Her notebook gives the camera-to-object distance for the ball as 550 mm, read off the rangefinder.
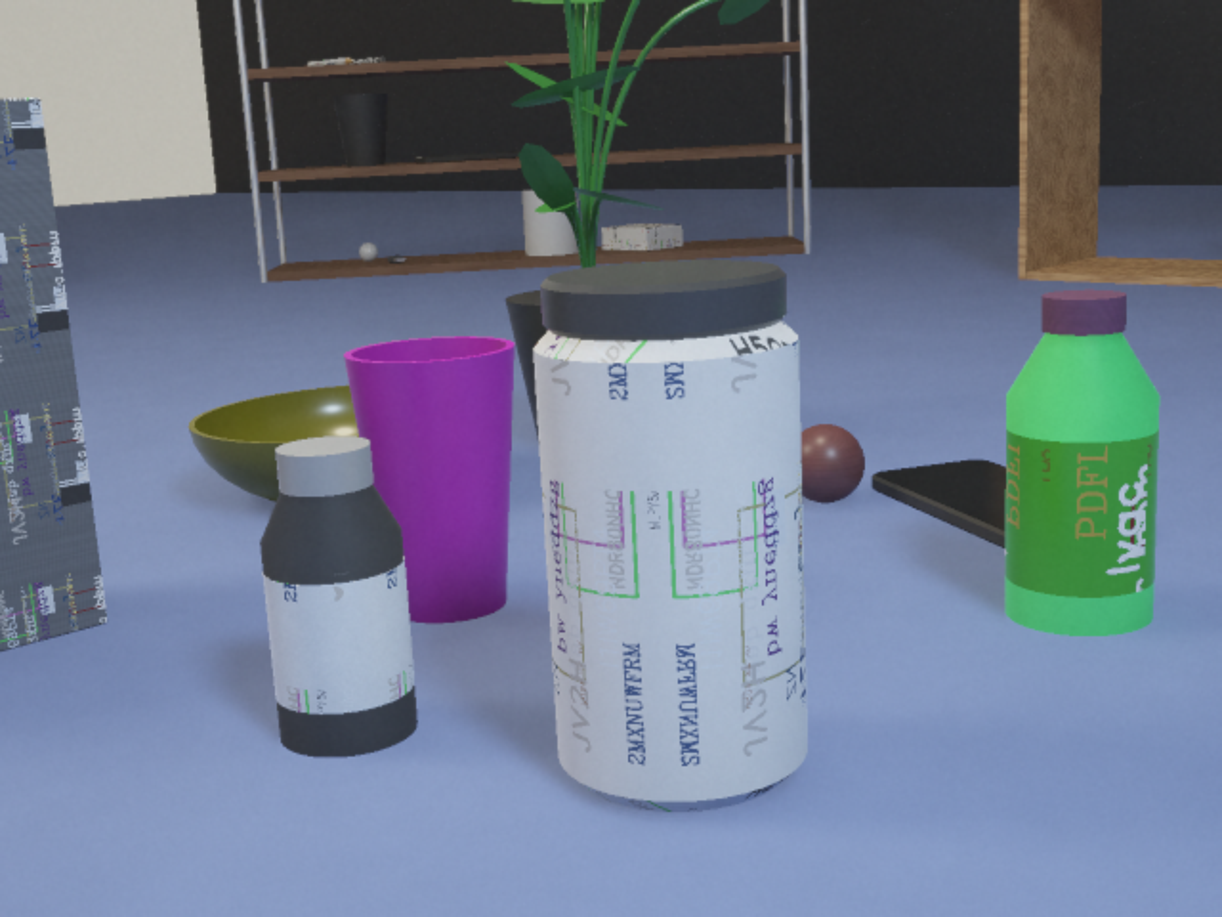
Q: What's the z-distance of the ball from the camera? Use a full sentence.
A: Relative to the camera, the ball sits at a depth of 550 mm.
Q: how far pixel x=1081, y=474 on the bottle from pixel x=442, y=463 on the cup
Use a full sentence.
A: The segment joining pixel x=1081, y=474 on the bottle and pixel x=442, y=463 on the cup has a length of 177 mm.
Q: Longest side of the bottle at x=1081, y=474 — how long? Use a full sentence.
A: The longest visible dimension of the bottle at x=1081, y=474 is 93 mm.
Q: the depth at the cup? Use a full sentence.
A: The camera is separated from the cup by 436 mm.
